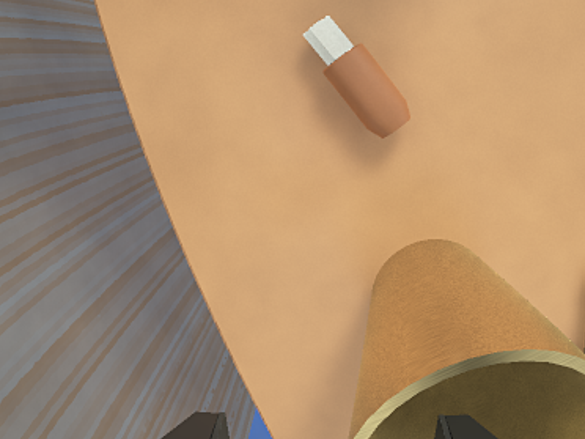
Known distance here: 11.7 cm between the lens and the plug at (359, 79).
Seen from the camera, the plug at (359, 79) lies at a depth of 11.7 cm.
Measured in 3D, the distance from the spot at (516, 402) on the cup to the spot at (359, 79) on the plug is 9.6 cm.
